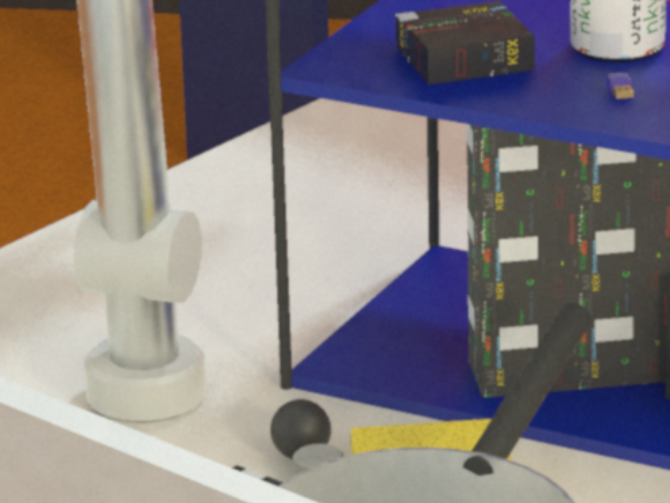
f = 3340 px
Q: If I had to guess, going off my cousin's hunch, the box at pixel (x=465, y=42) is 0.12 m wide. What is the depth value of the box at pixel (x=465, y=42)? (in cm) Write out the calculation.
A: Actual size ≈ 9.6 cm
Endpoints: (399, 51), (531, 33)
Apparent size = √((531 - 399)² + (51 - 33)²) = 133 px
Depth = focal length × actual size / apparent size = 3340 × 9.6 / 133 = 241.1 cm
